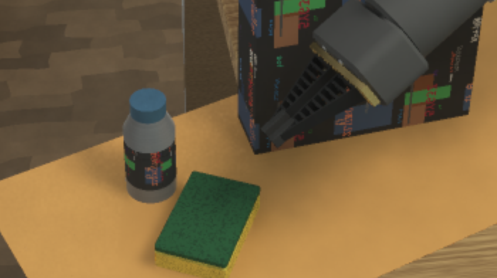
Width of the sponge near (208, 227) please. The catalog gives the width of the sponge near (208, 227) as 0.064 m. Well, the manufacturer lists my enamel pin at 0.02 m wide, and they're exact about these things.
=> 0.064 m
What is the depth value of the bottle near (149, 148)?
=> 1.064 m
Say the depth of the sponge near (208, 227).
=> 1.043 m
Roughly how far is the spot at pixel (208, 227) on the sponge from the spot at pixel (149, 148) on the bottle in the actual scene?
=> 0.081 m
